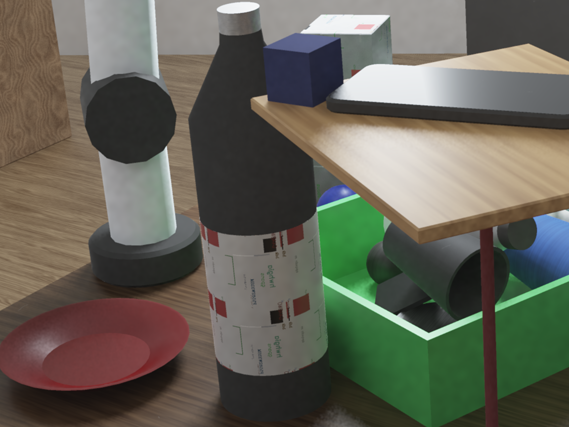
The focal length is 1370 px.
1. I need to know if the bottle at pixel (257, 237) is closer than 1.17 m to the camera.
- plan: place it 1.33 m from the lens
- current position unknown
yes
